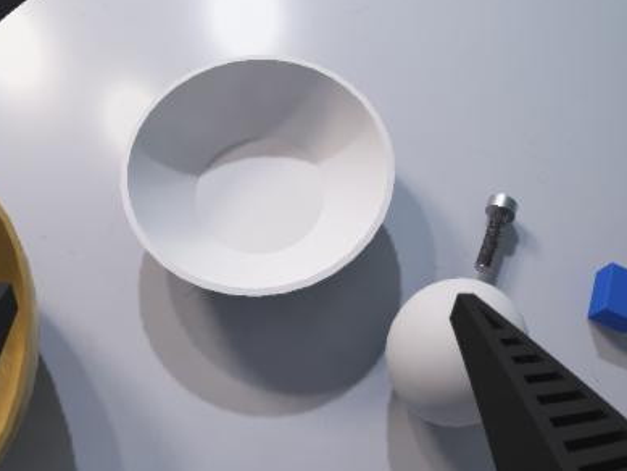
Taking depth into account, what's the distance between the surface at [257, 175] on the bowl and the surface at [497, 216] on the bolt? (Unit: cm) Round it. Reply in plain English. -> They're about 12 cm apart.
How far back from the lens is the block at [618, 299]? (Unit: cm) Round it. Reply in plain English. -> Its depth is about 21 cm.
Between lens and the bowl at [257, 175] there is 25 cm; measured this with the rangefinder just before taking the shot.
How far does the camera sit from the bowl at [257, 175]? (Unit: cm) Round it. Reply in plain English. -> From what you told me, 25 cm.
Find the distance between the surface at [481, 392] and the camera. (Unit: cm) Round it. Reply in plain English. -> Depth: 10 cm.
